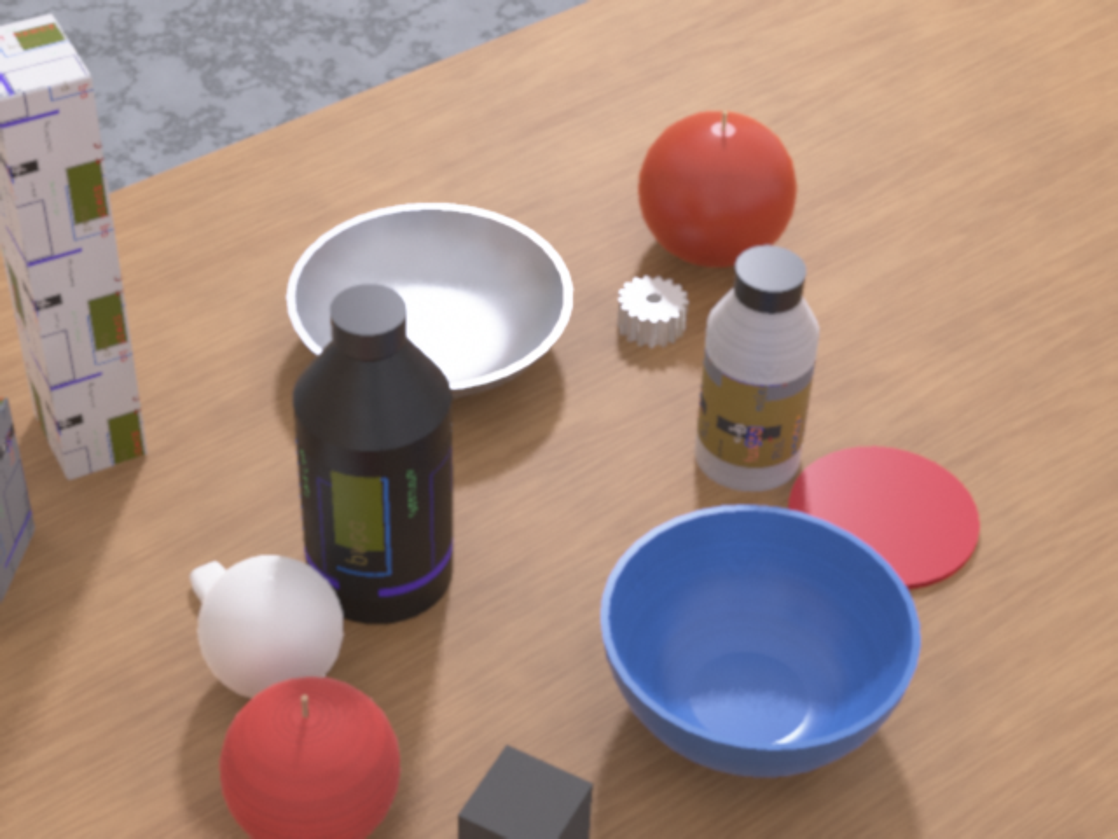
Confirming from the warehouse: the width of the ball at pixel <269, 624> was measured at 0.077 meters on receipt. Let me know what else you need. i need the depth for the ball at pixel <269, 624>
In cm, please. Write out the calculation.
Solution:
Real size = 7.7 cm (as stated)
Opposite edges: (199, 645), (336, 601)
Apparent size = √((336 − 199)² + (645 − 601)²) = 144 px
Focal length ≈ 2110 px
Distance = focal length × real size ÷ apparent size = 2110 × 7.7 ÷ 144 = 112.8 cm
